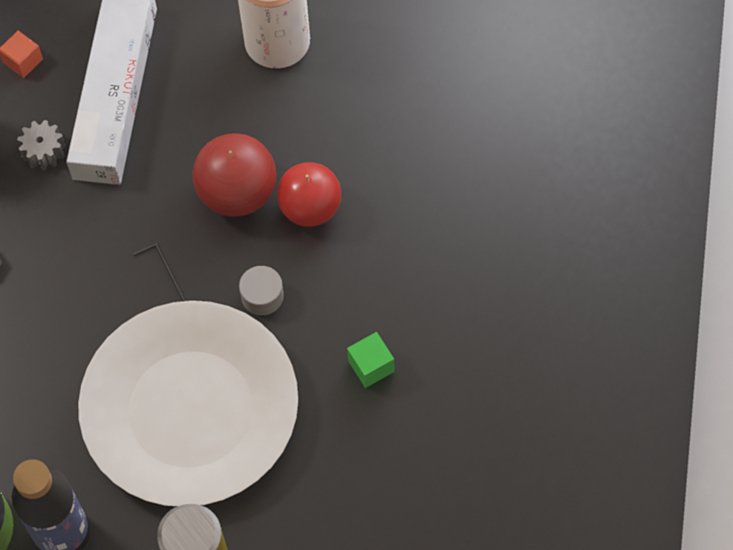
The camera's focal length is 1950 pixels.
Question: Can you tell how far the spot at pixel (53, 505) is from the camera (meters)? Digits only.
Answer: 1.65

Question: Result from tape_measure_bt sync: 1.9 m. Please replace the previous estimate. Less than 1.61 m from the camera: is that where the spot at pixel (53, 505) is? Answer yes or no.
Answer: no

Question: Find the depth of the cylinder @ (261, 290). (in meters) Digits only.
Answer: 2.11

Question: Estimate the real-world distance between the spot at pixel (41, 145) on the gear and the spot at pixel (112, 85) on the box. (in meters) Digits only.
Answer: 0.1

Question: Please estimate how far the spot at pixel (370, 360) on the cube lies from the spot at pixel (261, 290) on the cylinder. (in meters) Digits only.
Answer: 0.15

